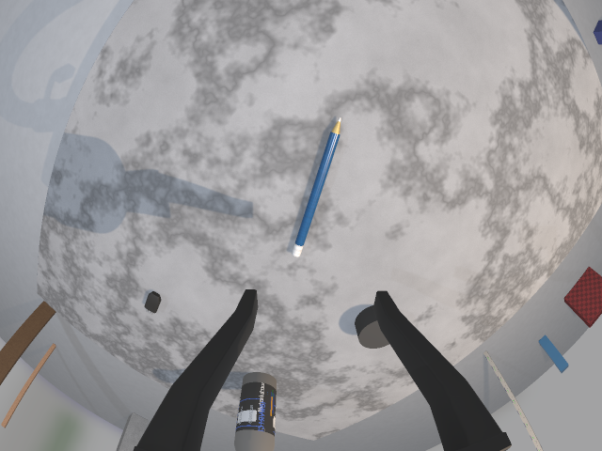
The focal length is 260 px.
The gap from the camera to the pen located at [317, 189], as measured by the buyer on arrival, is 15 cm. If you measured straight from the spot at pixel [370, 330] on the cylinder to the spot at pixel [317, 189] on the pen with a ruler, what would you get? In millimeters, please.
114

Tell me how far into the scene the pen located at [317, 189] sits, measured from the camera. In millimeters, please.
150

